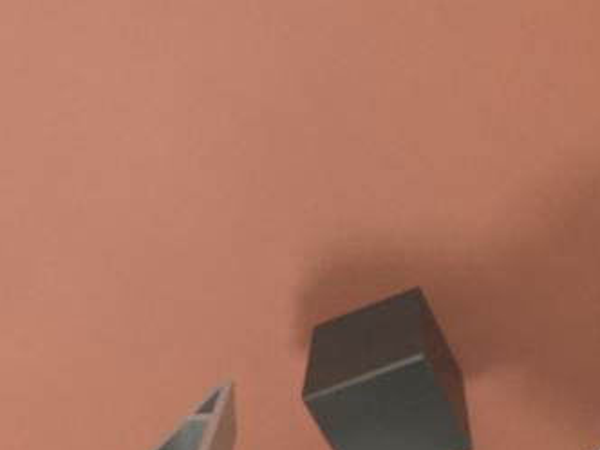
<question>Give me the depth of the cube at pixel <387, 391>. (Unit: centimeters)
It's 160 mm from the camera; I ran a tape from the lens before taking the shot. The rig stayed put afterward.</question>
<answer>16 centimetres</answer>
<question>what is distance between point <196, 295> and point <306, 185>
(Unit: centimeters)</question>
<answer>4.1 centimetres</answer>
